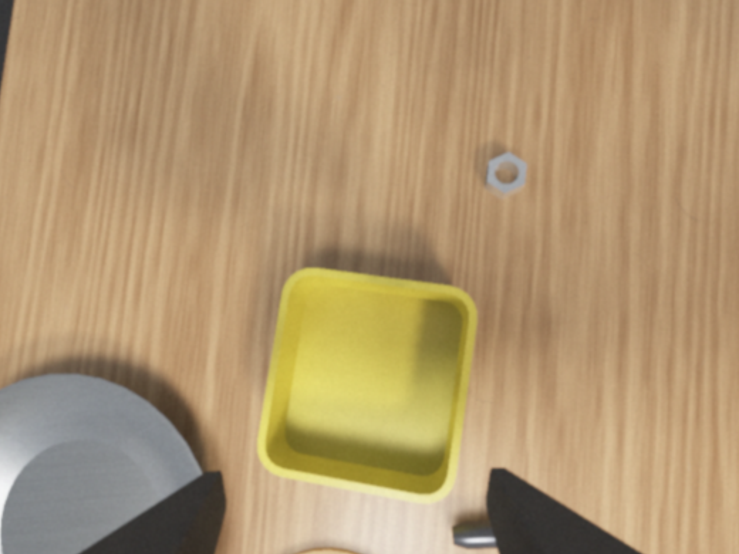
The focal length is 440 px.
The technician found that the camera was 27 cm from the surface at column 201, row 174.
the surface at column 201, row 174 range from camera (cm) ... 27
